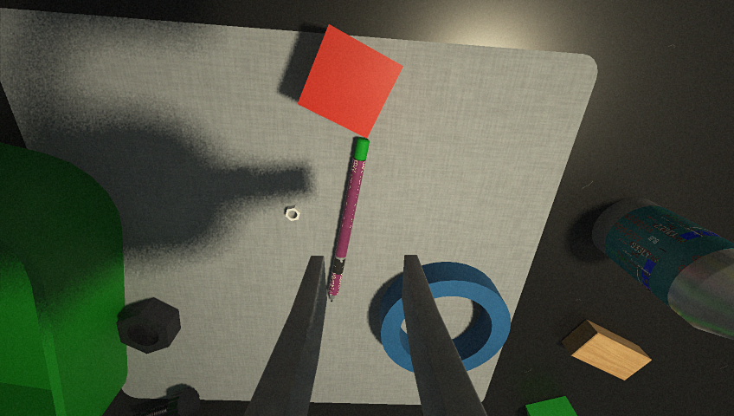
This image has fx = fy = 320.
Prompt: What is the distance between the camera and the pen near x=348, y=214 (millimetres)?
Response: 233 mm

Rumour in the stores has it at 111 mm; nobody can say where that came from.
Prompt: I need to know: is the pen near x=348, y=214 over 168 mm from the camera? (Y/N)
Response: Y

